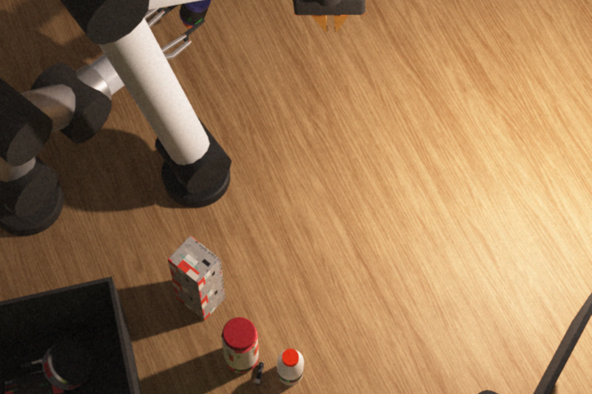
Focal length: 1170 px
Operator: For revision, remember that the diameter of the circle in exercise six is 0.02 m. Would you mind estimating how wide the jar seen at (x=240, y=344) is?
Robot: 0.06 m
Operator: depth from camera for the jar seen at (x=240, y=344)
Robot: 2.03 m
